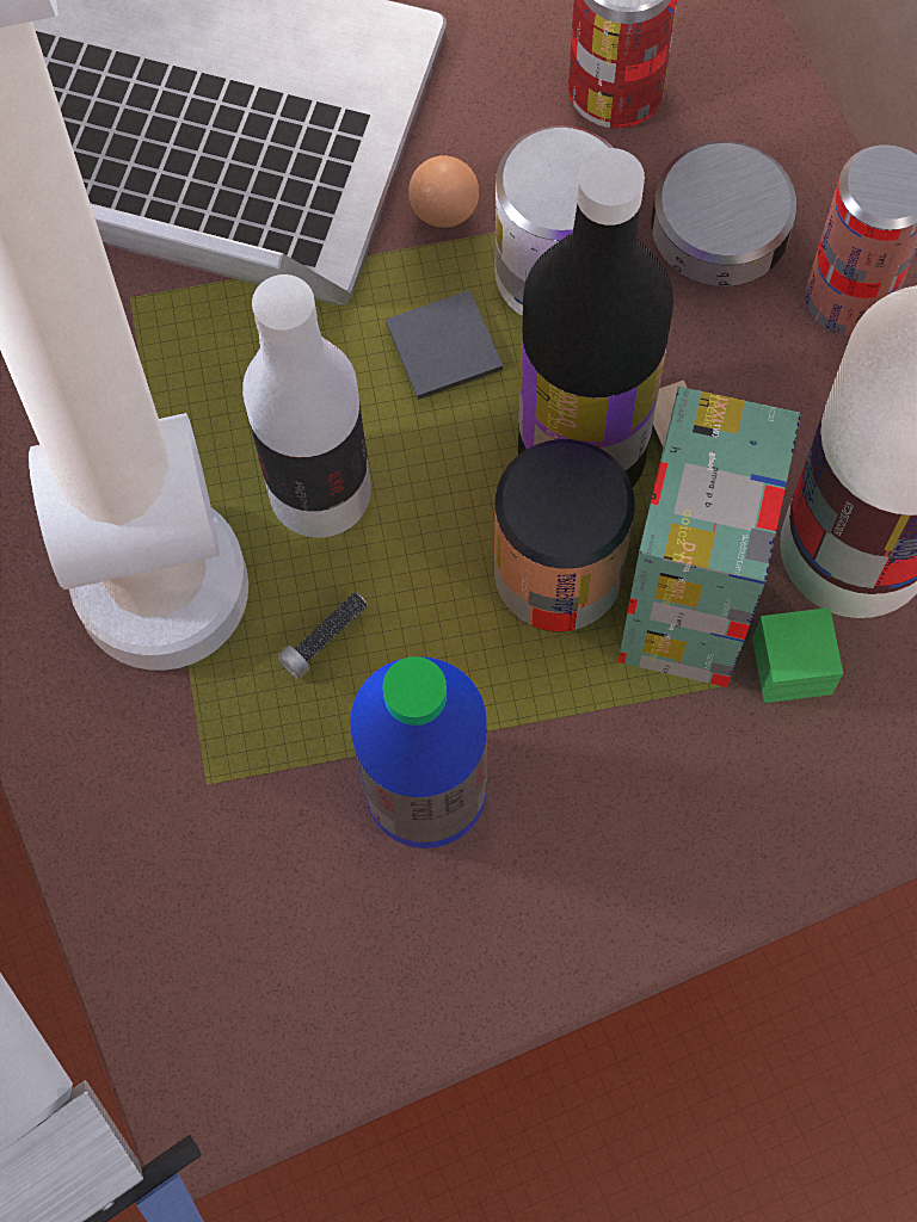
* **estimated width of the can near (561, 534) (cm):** 7
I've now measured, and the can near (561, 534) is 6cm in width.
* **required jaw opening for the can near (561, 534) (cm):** 6
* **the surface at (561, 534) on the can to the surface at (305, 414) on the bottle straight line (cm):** 12
